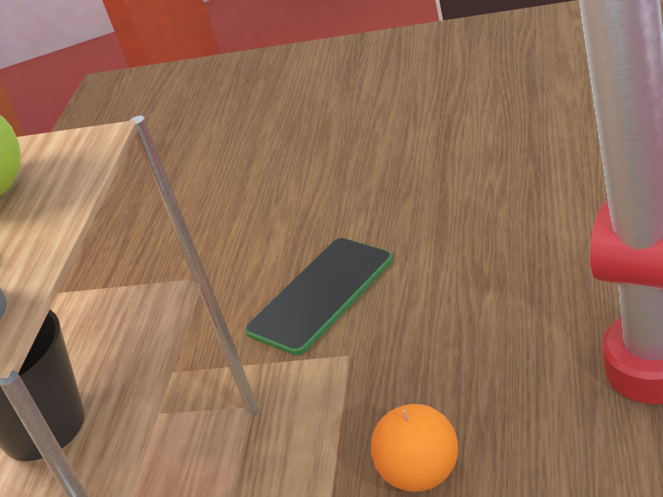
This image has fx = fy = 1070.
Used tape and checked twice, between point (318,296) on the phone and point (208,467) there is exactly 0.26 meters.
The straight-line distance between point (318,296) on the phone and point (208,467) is 0.26 meters.
